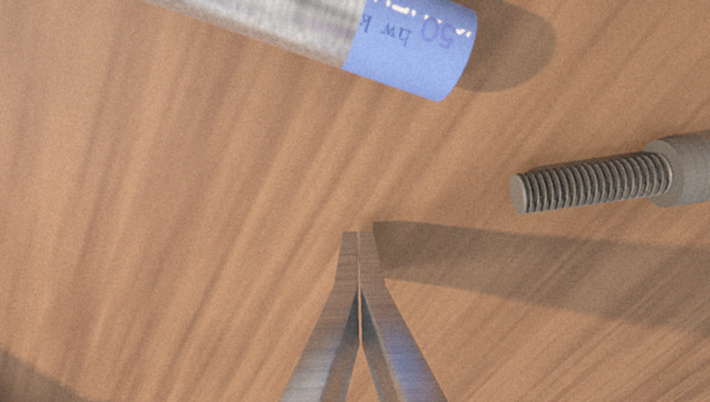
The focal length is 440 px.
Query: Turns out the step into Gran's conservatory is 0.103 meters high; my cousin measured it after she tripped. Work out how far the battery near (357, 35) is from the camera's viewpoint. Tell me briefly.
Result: The depth is 0.087 meters.
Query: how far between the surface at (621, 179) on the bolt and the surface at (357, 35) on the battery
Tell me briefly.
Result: They're about 0.081 meters apart.
